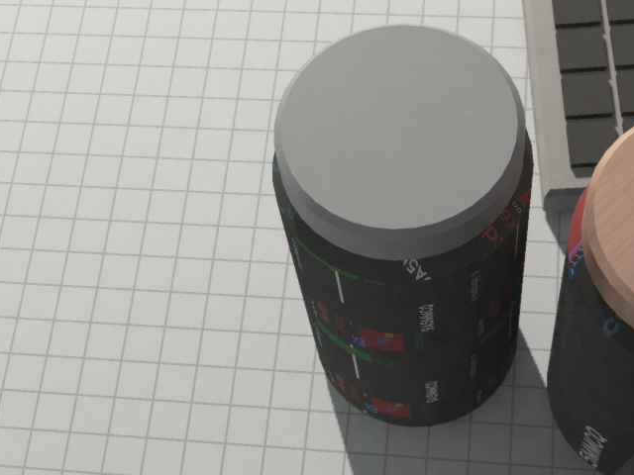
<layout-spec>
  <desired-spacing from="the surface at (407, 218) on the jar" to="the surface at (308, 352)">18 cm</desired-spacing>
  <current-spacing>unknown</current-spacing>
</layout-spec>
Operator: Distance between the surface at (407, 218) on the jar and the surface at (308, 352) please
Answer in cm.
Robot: 15 cm
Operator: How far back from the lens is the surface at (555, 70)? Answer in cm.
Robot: 47 cm
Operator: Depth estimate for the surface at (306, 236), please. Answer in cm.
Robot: 33 cm
